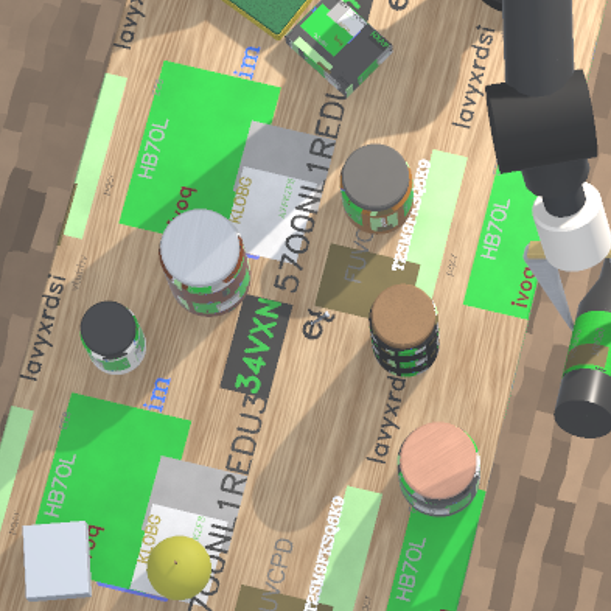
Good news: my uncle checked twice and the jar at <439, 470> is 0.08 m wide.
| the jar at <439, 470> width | 0.08 m |
